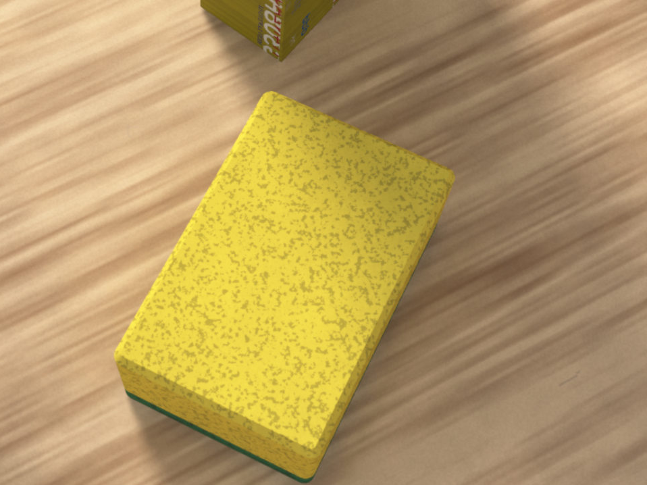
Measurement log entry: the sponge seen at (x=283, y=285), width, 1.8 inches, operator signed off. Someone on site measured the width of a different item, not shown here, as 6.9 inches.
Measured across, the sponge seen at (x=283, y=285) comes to 1.8 inches.
